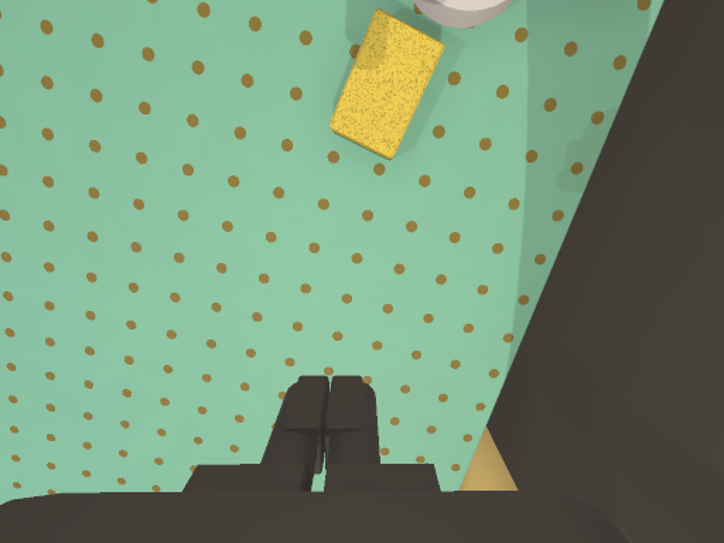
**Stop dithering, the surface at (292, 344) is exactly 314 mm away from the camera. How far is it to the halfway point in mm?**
157 mm

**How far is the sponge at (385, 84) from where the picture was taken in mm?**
~230 mm

